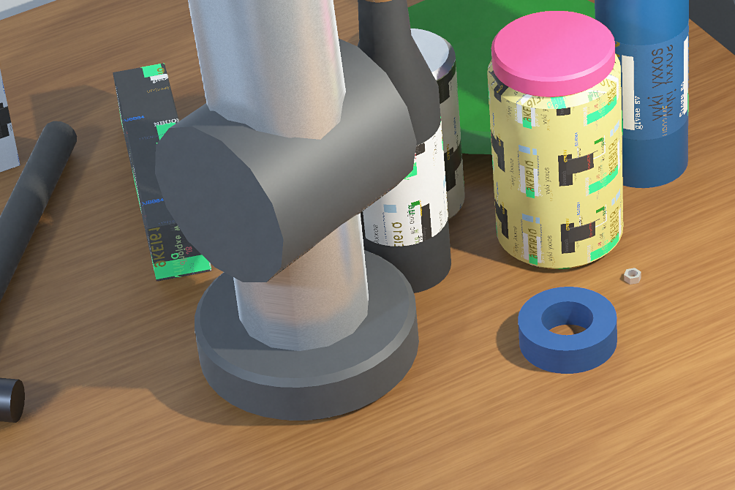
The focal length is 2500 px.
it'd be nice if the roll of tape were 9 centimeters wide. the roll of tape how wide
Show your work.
Distance ~ 153.9 cm
Endpoints: (518, 330), (616, 330)
Size in the image = 616 - 518 = 98 px
Actual size = distance * size in the image / focal length = 153.9 * 98 / 2500 = 6.0 cm
